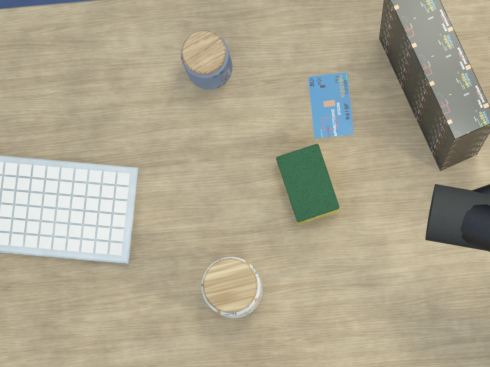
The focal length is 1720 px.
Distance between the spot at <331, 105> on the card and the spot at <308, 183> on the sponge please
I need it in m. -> 0.12 metres
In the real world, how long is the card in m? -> 0.09 metres
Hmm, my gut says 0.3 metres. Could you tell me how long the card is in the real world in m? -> 0.09 metres
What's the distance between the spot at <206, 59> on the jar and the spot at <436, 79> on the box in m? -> 0.34 metres
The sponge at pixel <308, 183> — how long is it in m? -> 0.1 metres
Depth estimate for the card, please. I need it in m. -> 2.34 metres
